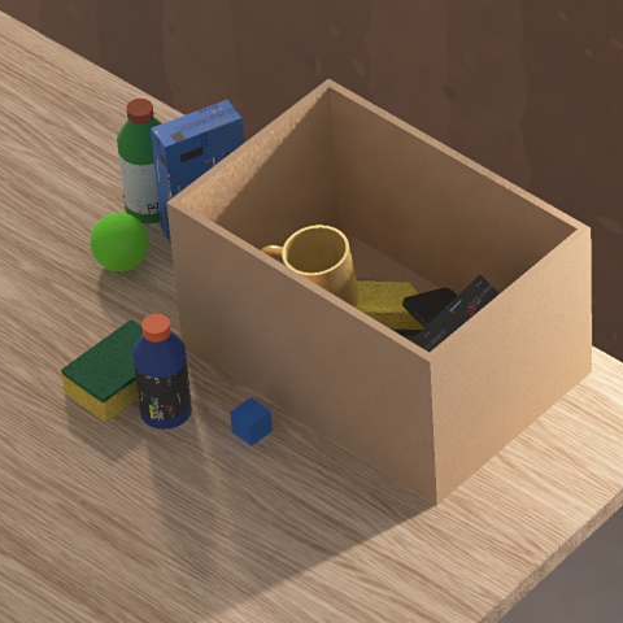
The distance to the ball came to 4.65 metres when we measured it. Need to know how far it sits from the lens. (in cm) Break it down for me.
Distance from the camera ≈ 465.0 cm, as given
So the depth is 465.0 cm.
